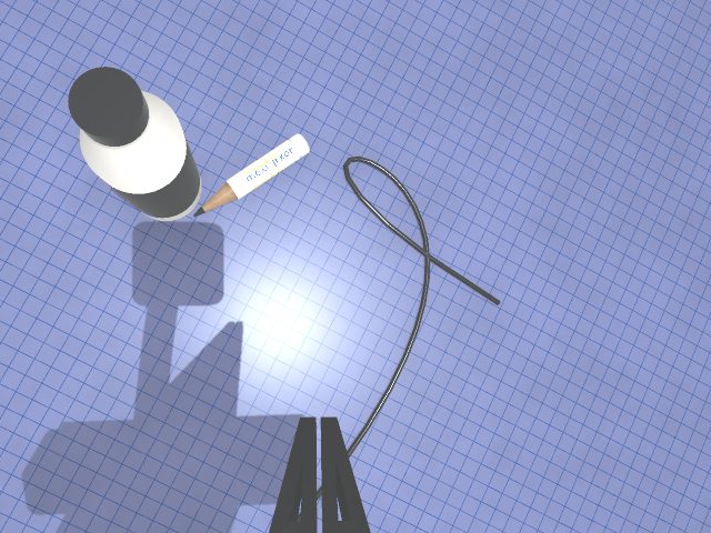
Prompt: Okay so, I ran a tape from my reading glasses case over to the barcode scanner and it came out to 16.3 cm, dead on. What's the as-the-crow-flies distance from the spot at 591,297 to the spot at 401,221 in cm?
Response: Just about 16.2 cm.

